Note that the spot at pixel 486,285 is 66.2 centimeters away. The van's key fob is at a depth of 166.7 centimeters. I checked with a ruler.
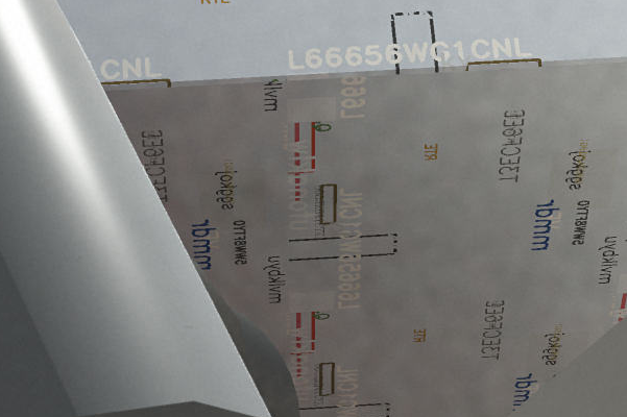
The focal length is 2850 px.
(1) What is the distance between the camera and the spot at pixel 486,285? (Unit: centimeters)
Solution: 66.2 centimeters
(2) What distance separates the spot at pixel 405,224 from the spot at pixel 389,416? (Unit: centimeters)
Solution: Around 8.7 centimeters
